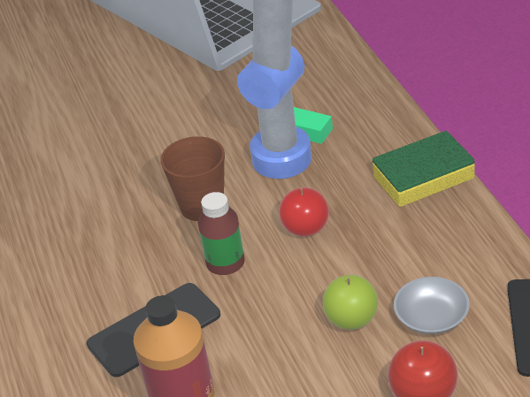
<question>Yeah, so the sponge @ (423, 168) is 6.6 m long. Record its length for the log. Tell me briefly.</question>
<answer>It looks closer to 0.118 m, so I'd double-check that 6.6 m.</answer>
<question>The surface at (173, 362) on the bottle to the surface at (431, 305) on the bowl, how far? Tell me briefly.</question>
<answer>I get 0.317 m.</answer>
